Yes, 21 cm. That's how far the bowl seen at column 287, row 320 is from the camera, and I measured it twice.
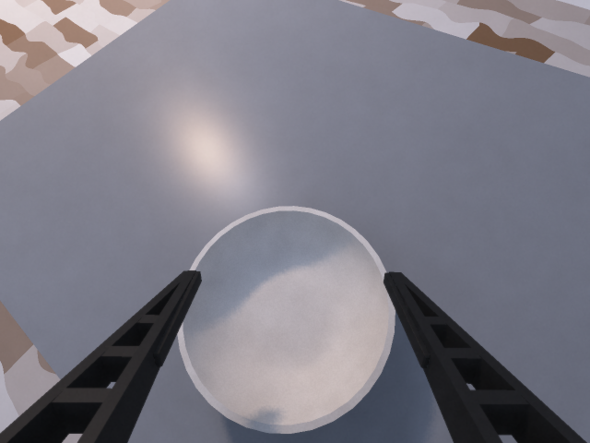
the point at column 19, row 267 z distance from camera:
25.6 cm
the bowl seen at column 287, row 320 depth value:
21 cm
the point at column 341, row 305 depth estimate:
21 cm
